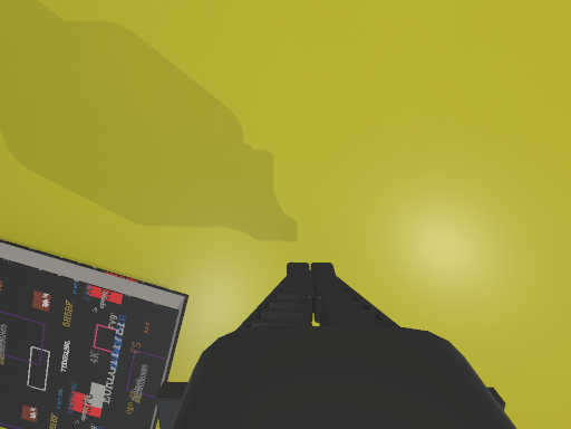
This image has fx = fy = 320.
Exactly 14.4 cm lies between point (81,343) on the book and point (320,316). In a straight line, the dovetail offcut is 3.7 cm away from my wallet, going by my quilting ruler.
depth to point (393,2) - 14.3 cm
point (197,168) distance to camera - 16.7 cm
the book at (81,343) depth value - 17.9 cm
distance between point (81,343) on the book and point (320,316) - 14.4 cm
